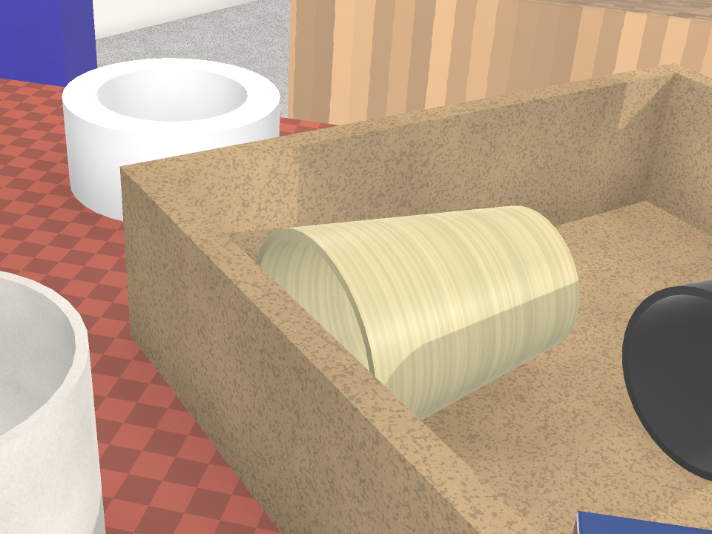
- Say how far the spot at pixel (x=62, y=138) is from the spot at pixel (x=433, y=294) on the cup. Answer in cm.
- Around 32.8 cm, point to point.
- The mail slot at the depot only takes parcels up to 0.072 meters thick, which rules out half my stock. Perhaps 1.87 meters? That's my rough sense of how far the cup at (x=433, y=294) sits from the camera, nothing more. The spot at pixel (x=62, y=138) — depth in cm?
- Estimated at 56.5 cm.
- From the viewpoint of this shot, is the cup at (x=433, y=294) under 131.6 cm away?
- yes
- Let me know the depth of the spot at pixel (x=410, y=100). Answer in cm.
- Maybe 179.6 cm.
